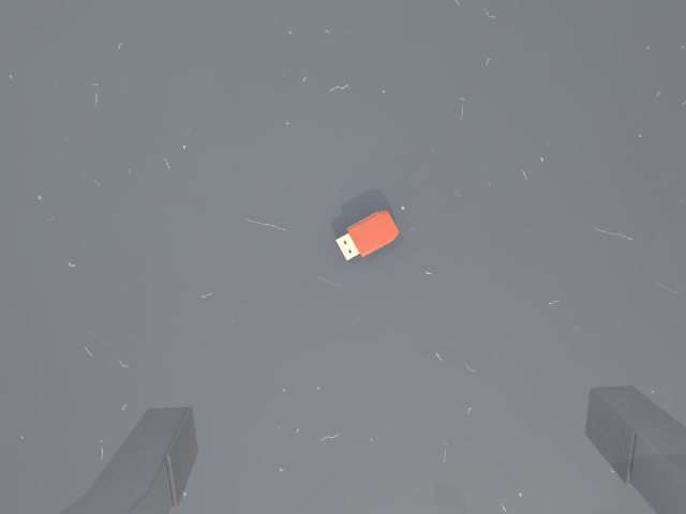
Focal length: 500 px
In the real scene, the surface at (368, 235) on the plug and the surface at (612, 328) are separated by 7 in, point to point.
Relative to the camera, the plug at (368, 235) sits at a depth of 12 in.
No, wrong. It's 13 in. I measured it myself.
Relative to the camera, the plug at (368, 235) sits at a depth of 13 in.
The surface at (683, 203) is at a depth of 14 in.
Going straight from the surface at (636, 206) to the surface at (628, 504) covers 9 in.
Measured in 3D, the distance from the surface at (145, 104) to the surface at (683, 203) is 15 in.
